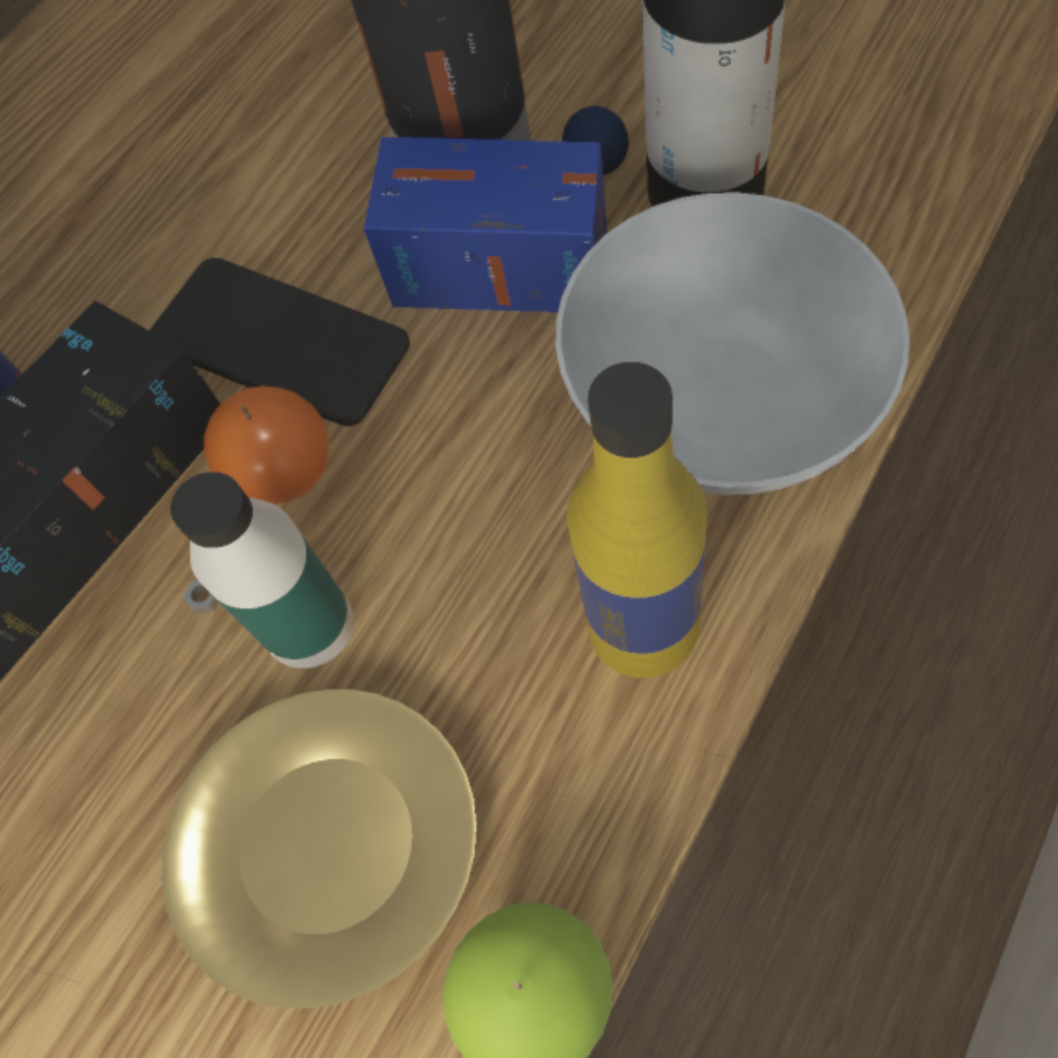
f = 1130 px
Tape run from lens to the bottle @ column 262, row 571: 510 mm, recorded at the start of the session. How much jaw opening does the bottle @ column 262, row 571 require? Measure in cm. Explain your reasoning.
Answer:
Distance ≈ 51.0 cm (from the question)
Edges: (223, 605), (297, 531)
Apparent size = √((297 - 223)² + (605 - 531)²) = 105 px
True size = distance · apparent size / focal length = 51.0 · 105 / 1130 = 4.7 cm
